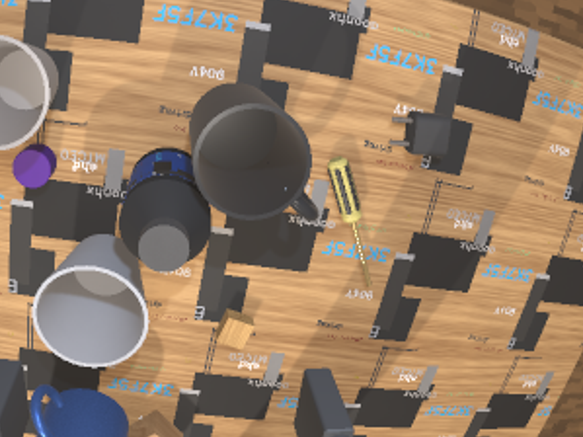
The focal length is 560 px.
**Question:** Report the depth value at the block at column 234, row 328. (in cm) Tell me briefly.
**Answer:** Depth: 47.4 centimeters.

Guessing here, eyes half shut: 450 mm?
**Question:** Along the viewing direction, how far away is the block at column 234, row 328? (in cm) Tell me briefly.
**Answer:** Estimated at 47.4 centimeters.

